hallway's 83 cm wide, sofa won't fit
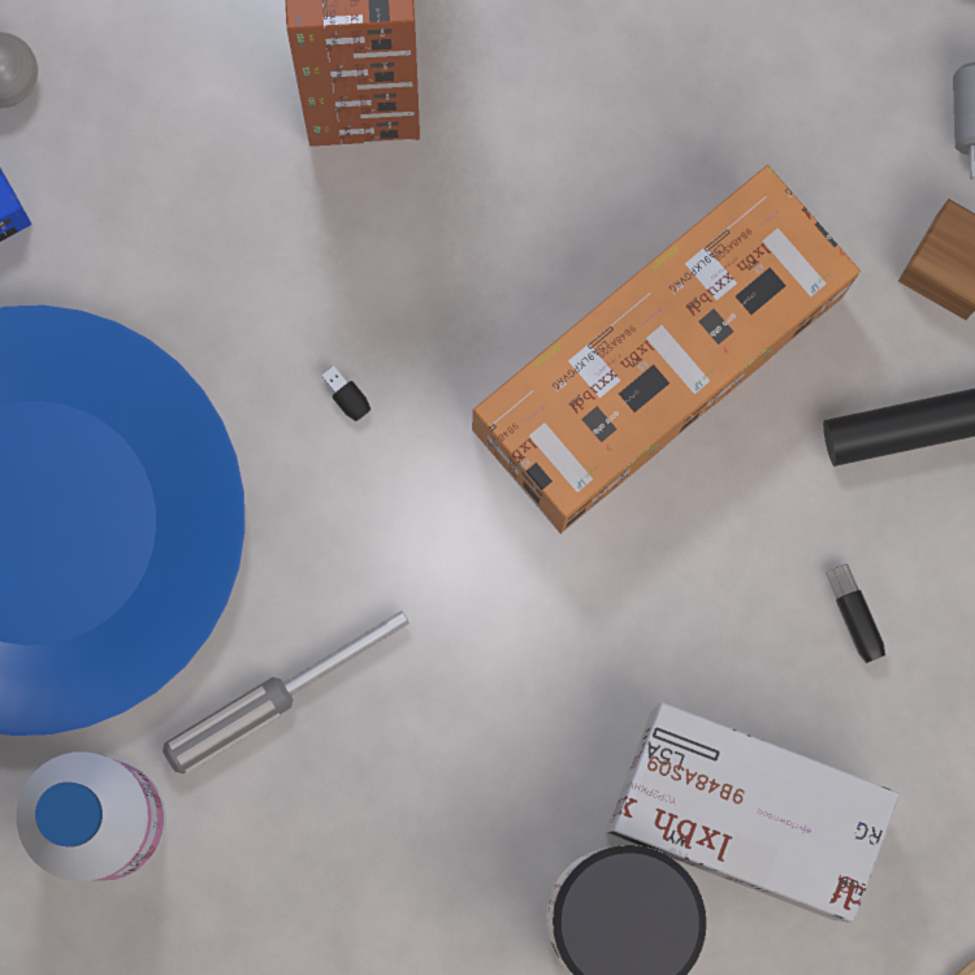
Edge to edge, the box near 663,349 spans 8 cm.
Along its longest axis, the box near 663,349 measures 20 cm.
